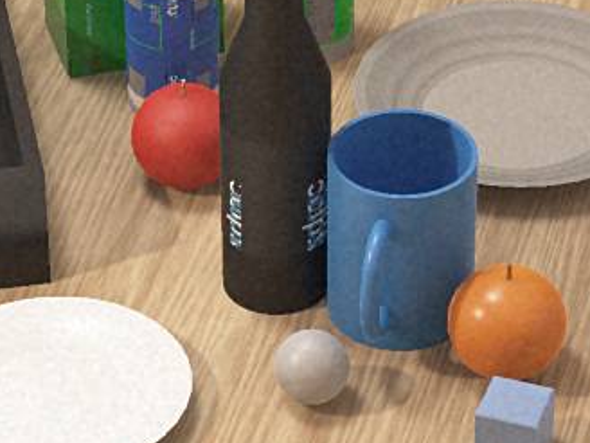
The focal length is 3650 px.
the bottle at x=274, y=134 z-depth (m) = 1.92
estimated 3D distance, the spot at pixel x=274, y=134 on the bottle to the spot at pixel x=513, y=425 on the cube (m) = 0.2
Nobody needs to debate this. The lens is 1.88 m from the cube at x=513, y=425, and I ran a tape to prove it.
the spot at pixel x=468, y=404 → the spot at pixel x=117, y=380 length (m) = 0.19
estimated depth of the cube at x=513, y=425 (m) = 1.88
